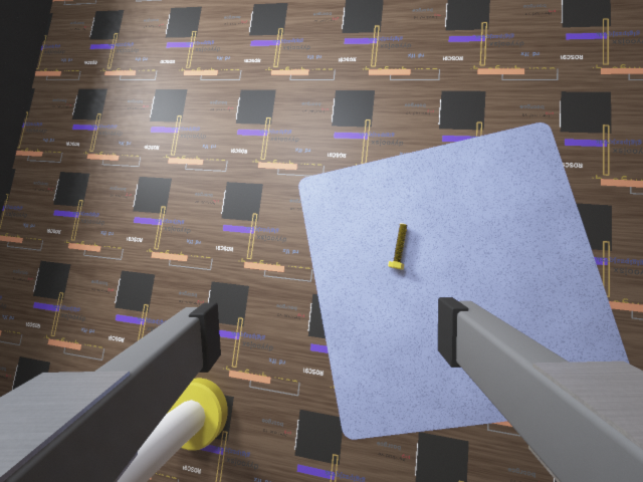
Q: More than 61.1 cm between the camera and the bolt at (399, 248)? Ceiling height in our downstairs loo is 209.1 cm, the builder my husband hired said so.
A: no
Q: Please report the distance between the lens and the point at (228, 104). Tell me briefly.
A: 49.1 cm or so.
